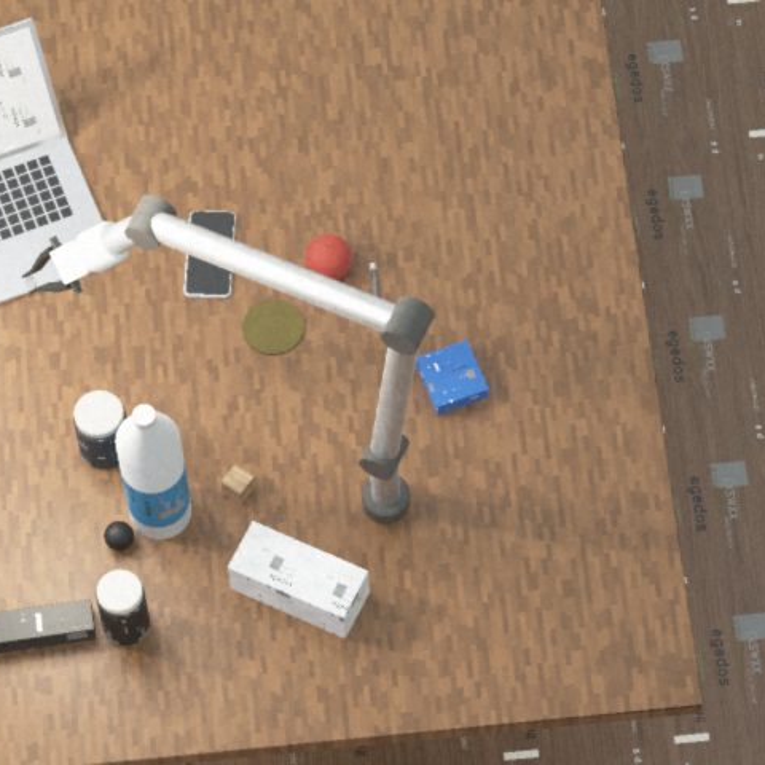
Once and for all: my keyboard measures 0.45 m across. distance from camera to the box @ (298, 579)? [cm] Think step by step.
Physical size ≈ 9.6 cm
Opposite edges: (285, 610), (312, 547)
Apparent size = √((312 − 285)² + (610 − 547)²) = 69 px
Focal length ≈ 3720 px
Depth = focal length × physical size / apparent size = 3720 × 9.6 / 69 = 517.6 cm
